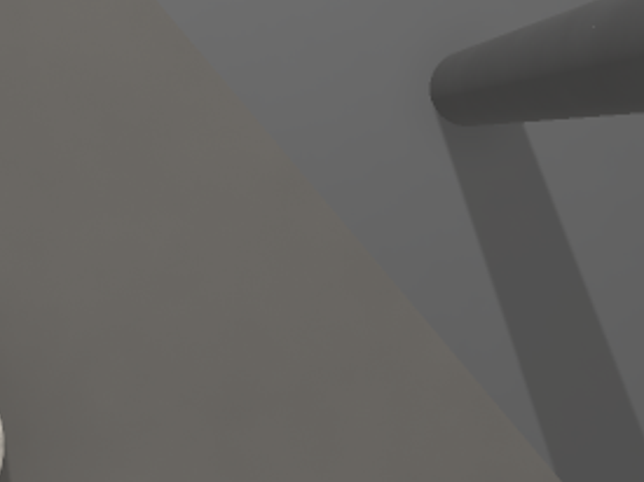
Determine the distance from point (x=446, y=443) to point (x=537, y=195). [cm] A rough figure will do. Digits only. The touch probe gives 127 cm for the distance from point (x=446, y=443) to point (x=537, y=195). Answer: 127
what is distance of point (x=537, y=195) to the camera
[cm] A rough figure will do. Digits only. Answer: 171
